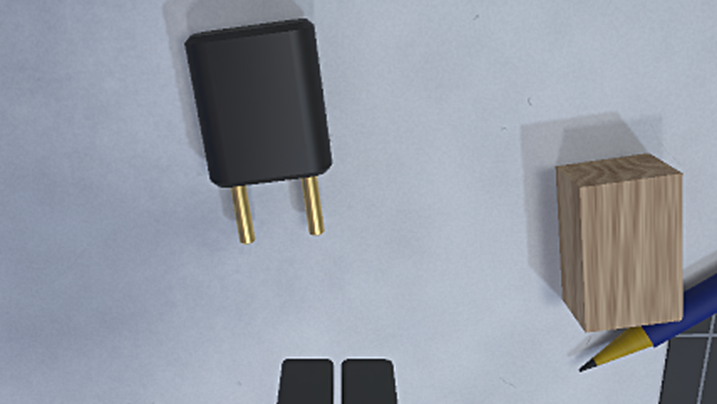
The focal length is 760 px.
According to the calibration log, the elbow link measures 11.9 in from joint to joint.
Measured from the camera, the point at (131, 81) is 7.9 in away.
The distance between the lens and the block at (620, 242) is 7.8 in.
